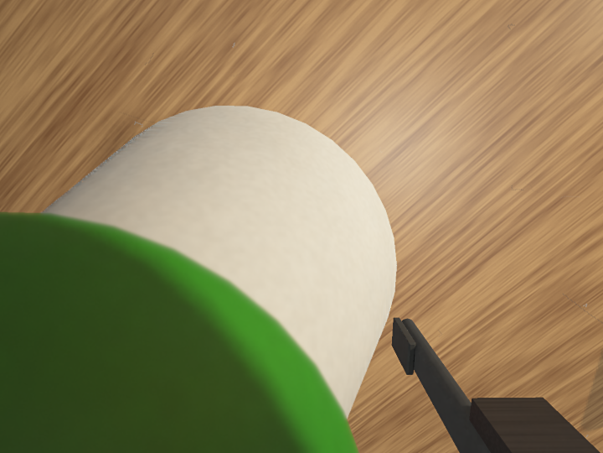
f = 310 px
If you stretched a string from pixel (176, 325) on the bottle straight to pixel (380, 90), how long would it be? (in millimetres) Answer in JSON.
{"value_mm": 160}
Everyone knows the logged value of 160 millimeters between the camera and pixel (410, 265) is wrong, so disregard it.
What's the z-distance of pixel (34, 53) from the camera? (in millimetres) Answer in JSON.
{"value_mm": 150}
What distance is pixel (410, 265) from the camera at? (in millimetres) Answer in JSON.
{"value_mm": 163}
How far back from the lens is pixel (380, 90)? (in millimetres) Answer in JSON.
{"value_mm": 148}
